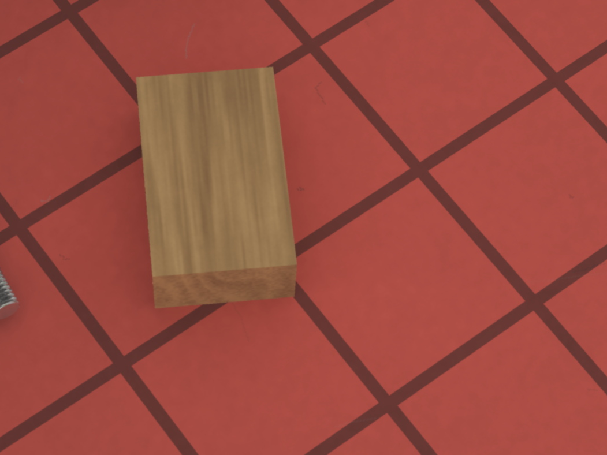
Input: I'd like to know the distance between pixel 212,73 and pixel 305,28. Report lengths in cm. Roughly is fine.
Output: 4
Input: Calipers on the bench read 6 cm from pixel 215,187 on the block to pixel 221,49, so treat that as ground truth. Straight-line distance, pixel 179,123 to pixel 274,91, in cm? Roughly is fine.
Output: 3
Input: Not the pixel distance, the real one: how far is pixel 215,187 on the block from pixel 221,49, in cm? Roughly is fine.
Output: 6
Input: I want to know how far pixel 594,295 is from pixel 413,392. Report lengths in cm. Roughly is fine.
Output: 6
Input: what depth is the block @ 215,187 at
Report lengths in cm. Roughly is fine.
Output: 51
